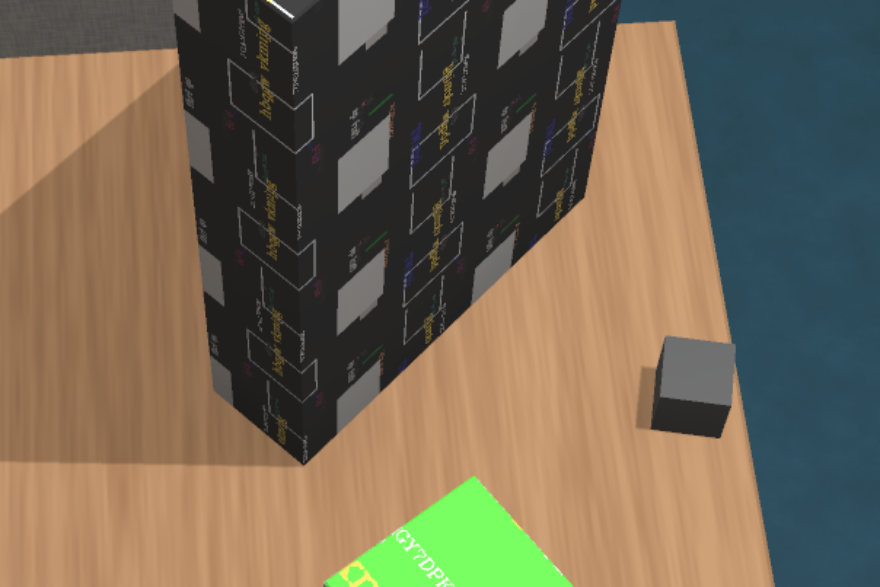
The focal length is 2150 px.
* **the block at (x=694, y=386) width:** 1.3 in.
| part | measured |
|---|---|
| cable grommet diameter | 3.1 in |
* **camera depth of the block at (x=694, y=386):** 35.3 in.
